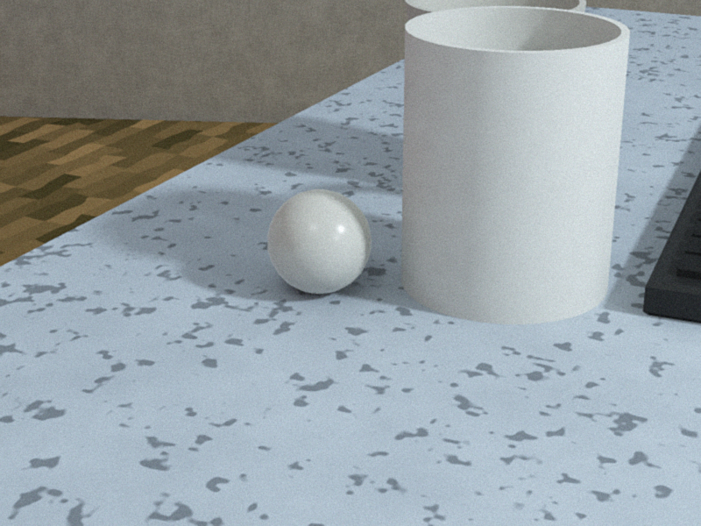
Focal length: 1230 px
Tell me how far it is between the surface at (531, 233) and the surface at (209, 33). 313 centimetres
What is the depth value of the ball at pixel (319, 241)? 45.1 centimetres
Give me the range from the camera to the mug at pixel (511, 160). 42.5 centimetres
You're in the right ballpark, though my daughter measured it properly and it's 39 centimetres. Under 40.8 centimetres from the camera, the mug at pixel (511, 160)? yes
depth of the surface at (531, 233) 39.9 centimetres
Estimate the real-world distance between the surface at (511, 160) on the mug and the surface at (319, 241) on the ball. 7 centimetres
